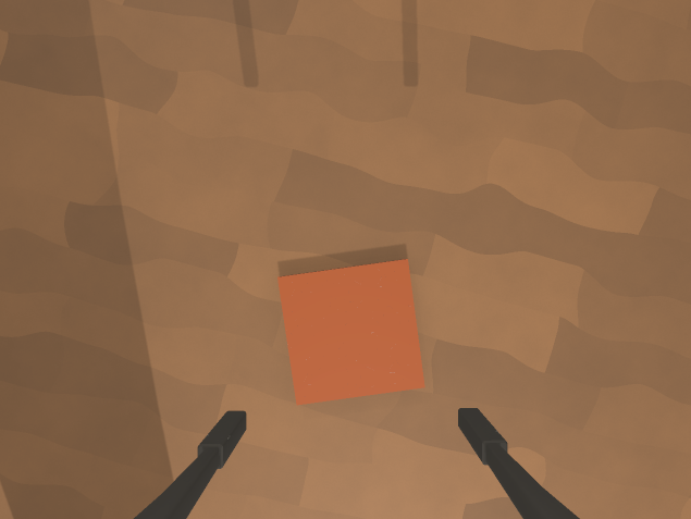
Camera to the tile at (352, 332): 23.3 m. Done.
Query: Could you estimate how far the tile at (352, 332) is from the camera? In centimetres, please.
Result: 23.3 m can't be right. It looks like about 23.3 cm.
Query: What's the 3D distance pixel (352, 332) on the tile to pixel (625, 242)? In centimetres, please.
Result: 18.3 cm.
